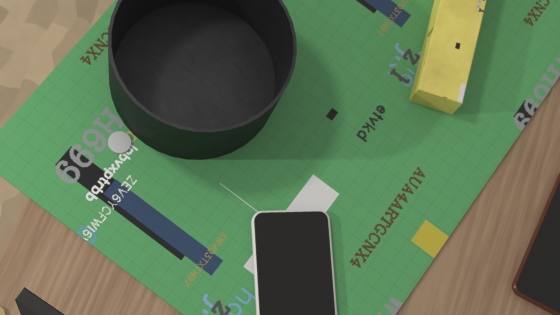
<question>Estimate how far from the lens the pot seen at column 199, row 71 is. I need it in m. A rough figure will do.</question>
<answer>1.09</answer>
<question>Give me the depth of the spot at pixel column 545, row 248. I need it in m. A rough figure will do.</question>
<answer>1.09</answer>
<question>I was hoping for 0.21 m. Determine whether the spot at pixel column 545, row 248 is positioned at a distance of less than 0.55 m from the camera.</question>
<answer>Nope</answer>
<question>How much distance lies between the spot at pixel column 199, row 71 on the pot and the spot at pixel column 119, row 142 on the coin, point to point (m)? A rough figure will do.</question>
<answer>0.11</answer>
